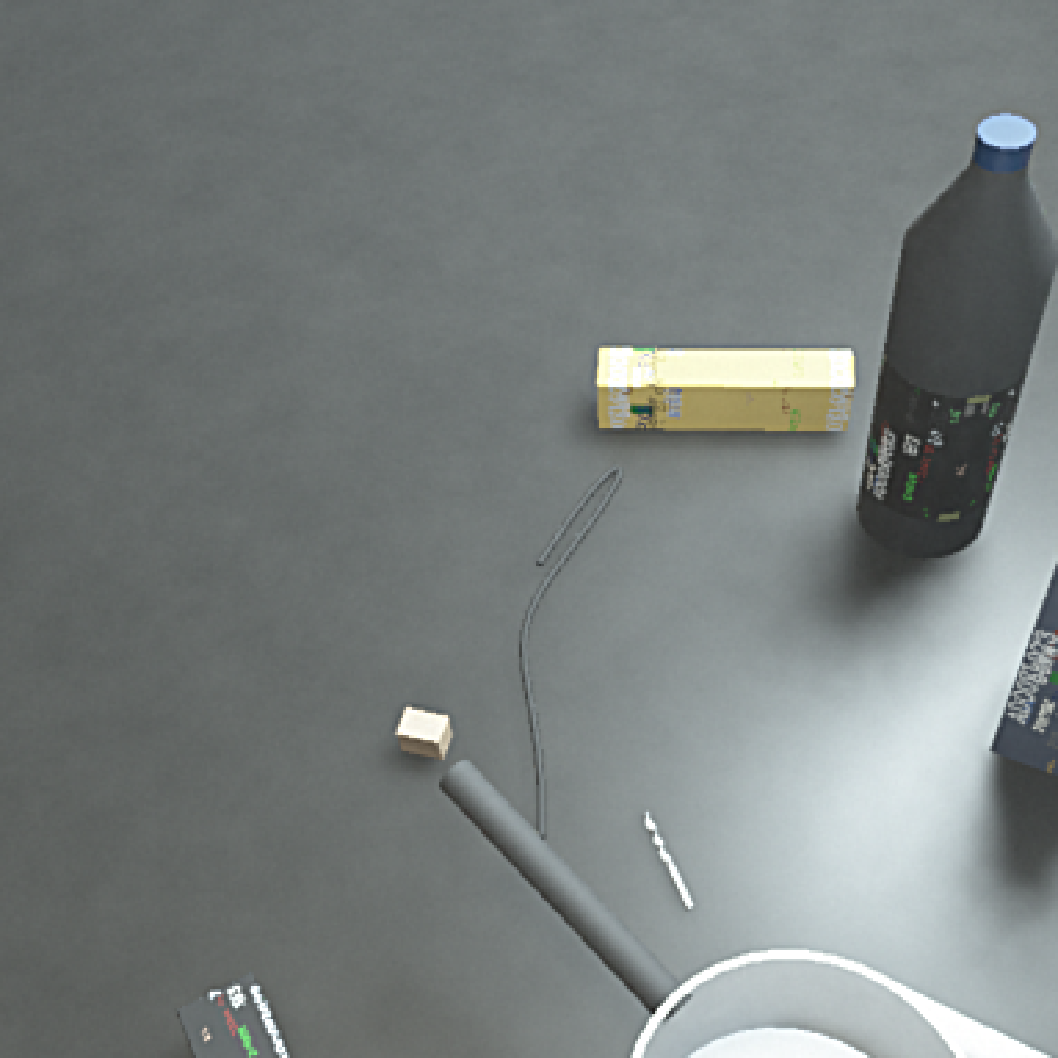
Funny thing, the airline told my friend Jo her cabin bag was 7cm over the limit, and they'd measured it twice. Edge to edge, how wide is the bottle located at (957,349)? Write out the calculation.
Depth ≈ 84.6 cm
Opposite edges: (890, 316), (1031, 356)
Size in pixels = √((1031 - 890)² + (356 - 316)²) = 147 px
Focal length ≈ 1410 px
Physical size = depth · size in pixels / focal length = 84.6 · 147 / 1410 = 8.8 cm
